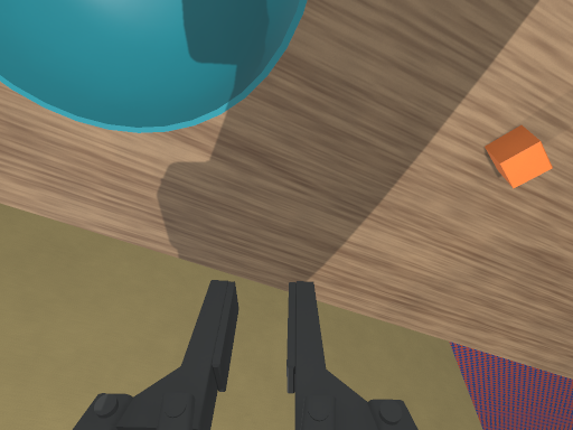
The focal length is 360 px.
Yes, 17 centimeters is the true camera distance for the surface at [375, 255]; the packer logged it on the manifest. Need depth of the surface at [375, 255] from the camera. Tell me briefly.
Using the given value, 17 centimeters.

